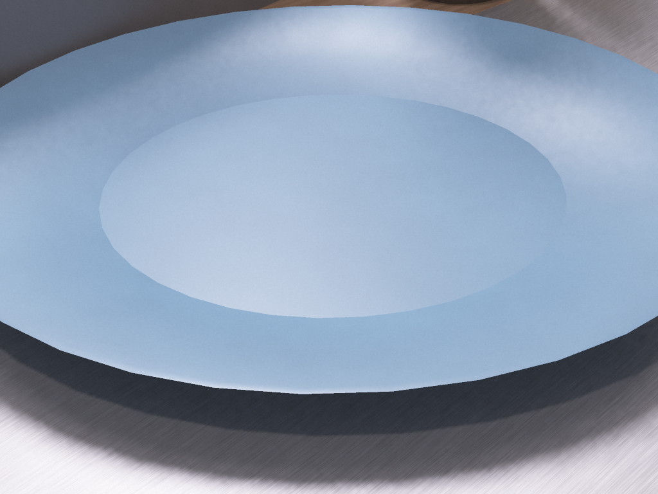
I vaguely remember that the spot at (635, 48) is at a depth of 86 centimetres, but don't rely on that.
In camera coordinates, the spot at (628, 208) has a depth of 52.2 centimetres.
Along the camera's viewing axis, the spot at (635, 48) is 65.7 centimetres out.
